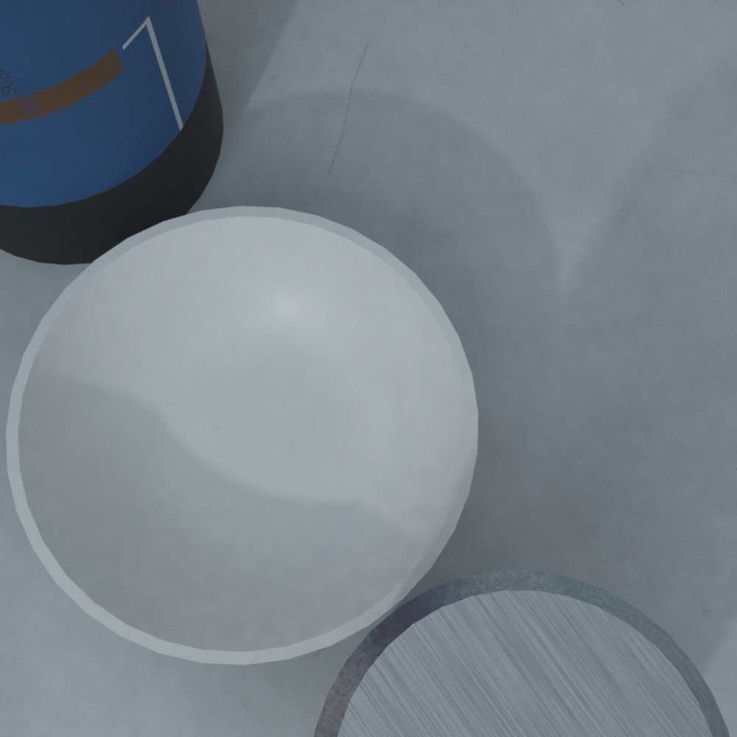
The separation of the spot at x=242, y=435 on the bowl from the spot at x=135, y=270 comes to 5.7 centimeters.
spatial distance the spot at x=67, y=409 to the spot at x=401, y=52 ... 16.1 centimeters
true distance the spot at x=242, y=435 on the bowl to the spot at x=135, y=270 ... 5.7 centimeters
